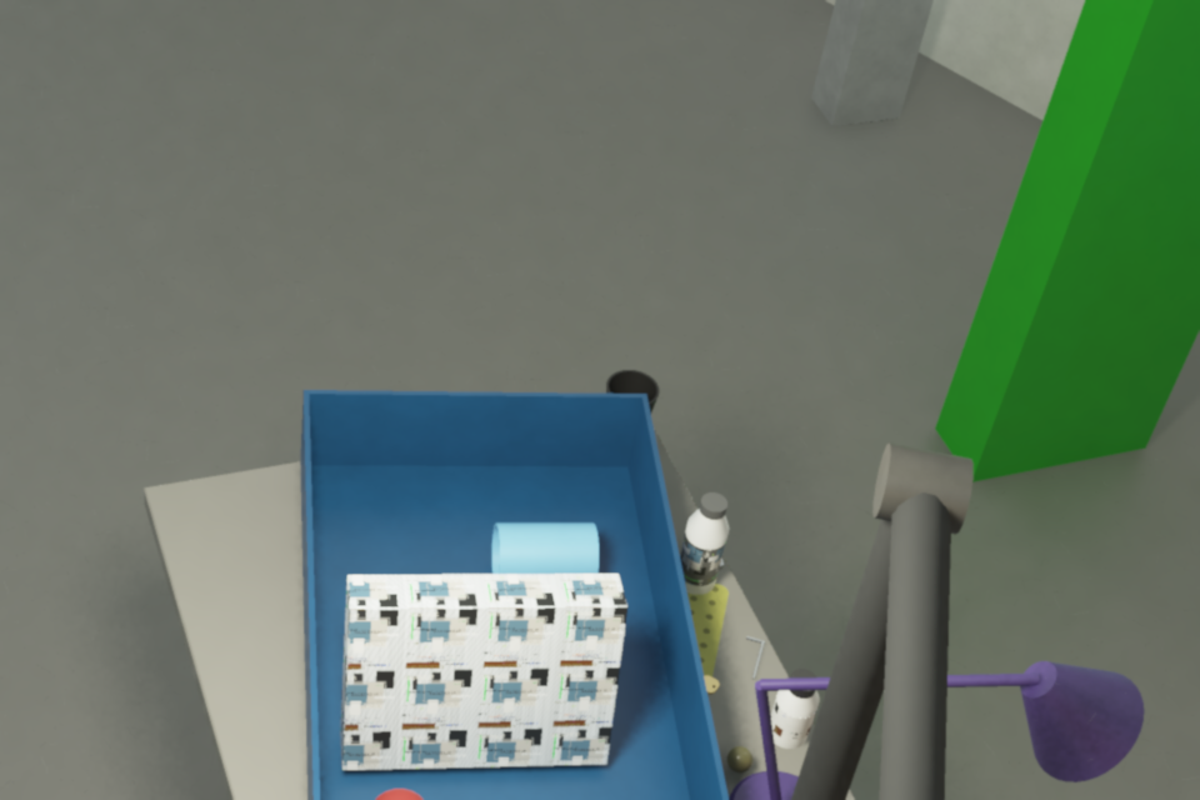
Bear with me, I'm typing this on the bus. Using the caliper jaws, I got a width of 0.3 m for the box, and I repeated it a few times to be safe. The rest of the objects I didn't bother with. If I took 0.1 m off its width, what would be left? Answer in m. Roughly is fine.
0.2
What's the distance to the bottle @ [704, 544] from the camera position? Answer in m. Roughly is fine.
2.4
